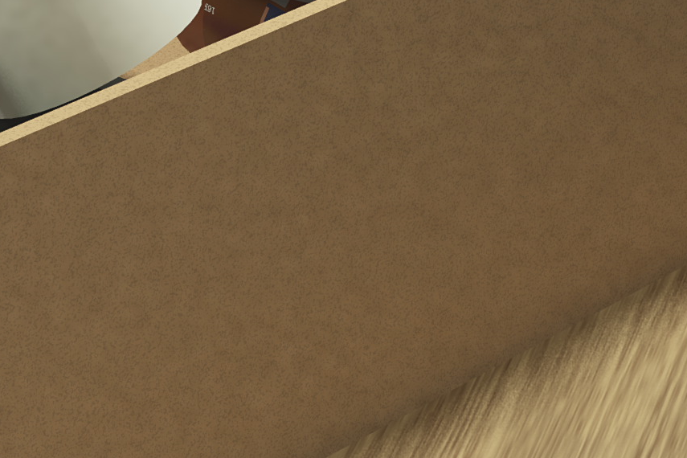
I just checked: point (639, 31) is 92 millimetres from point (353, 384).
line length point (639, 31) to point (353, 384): 92 millimetres
